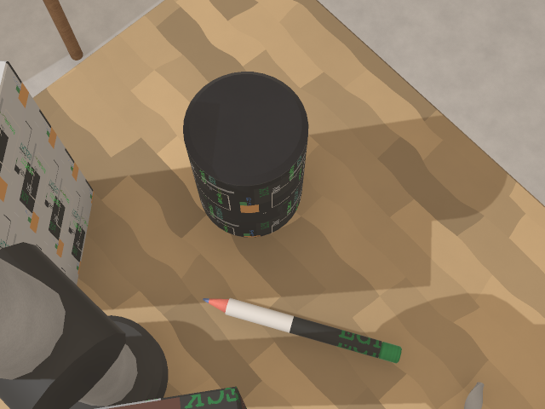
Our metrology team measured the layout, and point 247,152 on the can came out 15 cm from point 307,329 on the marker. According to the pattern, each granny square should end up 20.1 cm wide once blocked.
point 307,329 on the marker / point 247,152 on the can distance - 15 cm
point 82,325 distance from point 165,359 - 21 cm
